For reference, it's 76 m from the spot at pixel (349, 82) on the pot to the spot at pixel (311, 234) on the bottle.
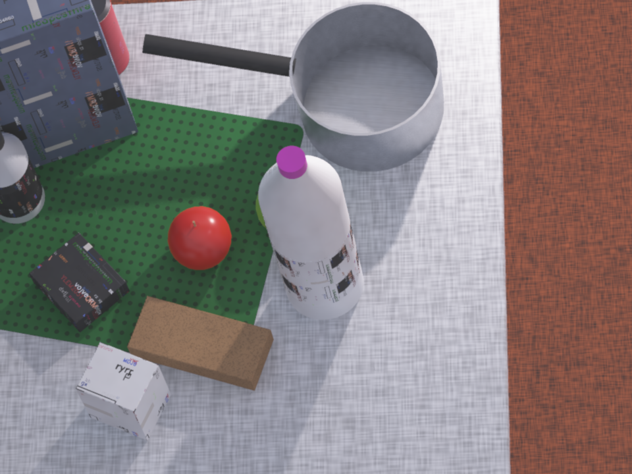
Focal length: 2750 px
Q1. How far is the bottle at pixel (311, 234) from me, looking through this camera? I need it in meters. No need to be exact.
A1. Roughly 2.9 m

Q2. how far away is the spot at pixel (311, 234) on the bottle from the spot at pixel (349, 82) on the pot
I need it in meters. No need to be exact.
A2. About 0.4 m, going by the photo. Is 76 m a typo?

